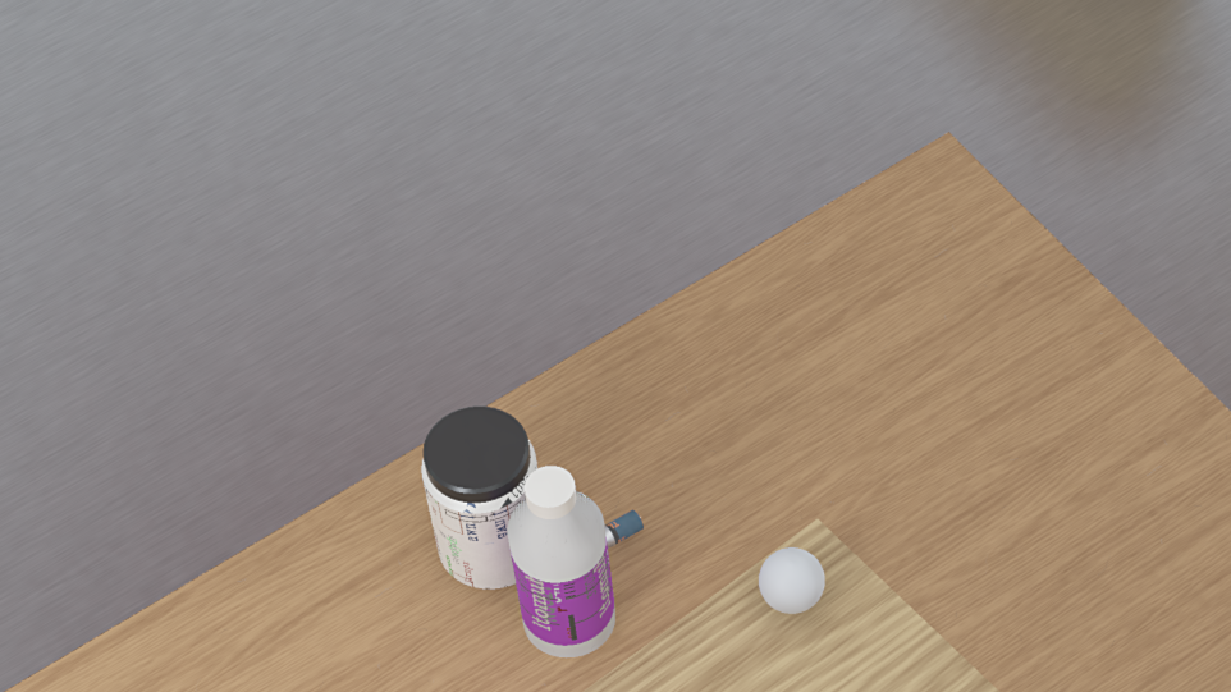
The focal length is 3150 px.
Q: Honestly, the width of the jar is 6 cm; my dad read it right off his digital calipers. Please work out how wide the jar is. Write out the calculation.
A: Physical size = 6.0 cm (as stated)
Answer: 6.0 cm
